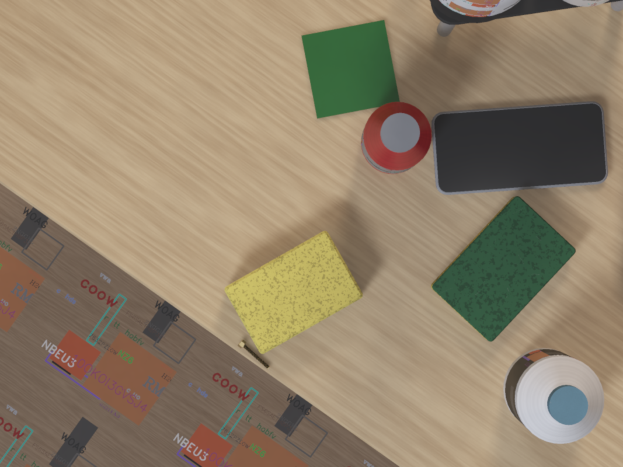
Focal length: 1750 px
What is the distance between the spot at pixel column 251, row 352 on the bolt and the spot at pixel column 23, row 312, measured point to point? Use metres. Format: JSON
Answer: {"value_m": 0.8}
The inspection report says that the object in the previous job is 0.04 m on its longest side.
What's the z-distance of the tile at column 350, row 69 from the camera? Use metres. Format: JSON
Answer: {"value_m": 1.49}
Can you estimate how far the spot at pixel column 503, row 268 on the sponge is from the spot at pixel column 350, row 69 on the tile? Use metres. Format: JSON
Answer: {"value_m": 0.21}
